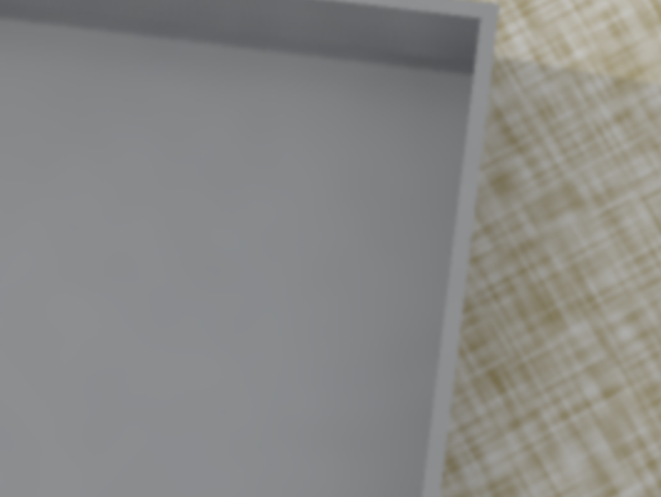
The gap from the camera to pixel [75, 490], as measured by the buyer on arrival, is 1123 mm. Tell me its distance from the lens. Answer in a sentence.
That's given as 1123 mm.
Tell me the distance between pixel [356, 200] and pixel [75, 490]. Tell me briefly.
96 mm
